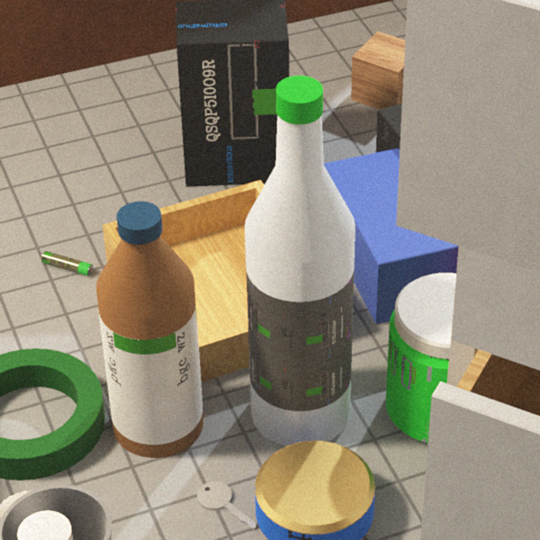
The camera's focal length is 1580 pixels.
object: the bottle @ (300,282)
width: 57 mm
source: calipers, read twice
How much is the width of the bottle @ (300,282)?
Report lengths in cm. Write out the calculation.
Actual span = 5.7 cm, as given
There's nothing to calculate: the width is 5.7 cm.
